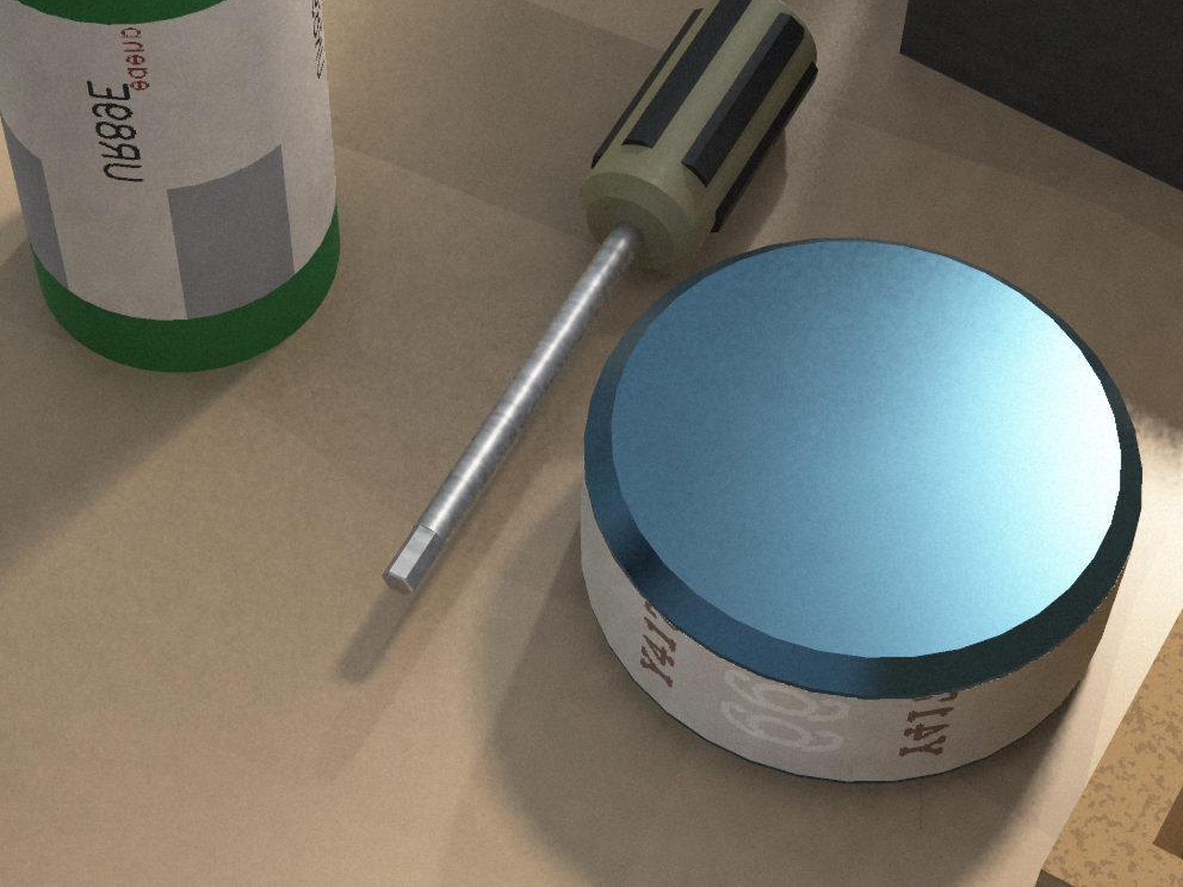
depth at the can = 16 inches.
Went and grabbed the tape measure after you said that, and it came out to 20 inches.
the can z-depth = 20 inches.
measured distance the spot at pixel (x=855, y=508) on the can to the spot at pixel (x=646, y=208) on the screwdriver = 4 inches.
